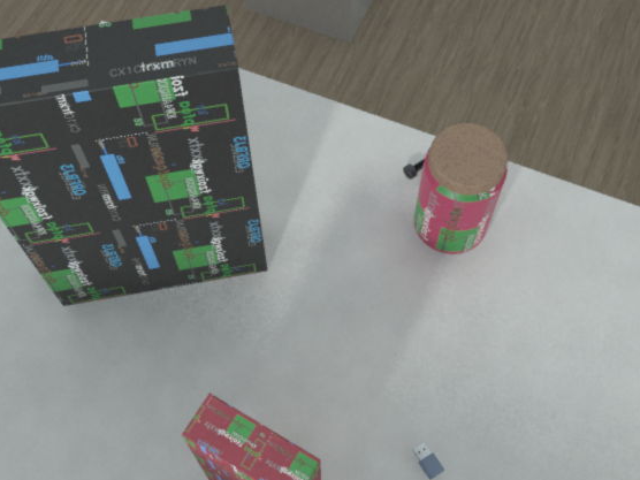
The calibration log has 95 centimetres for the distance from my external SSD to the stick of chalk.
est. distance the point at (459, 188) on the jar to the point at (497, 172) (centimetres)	4
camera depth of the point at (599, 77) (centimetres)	196
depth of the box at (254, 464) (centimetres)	57
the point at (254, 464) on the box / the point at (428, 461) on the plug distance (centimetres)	22
